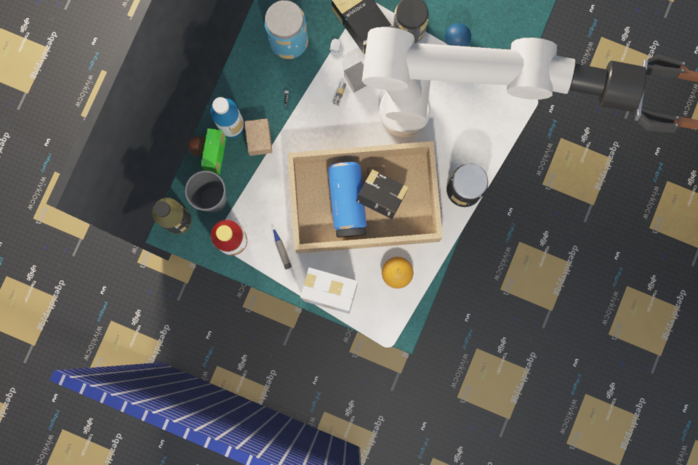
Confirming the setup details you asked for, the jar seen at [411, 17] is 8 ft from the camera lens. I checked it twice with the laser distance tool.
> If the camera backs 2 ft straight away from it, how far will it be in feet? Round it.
10 ft.
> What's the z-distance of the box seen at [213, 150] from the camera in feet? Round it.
8 ft.
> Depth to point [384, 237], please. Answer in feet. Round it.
8 ft.
